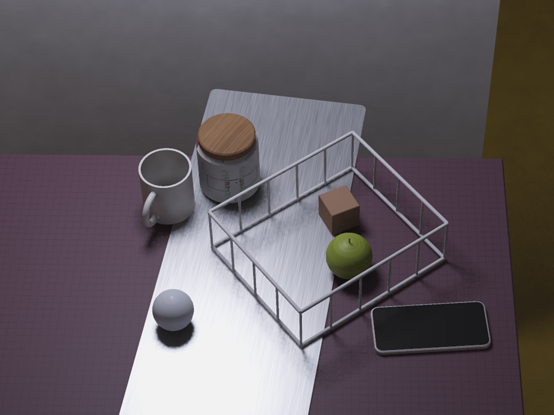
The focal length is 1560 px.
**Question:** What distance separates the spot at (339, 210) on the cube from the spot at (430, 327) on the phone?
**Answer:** About 22 cm

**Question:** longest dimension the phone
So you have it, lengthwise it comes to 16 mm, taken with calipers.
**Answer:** That 16 mm doesn't fit this picture. I'd estimate 16 cm.

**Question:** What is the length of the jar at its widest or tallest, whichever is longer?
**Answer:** About 12 cm

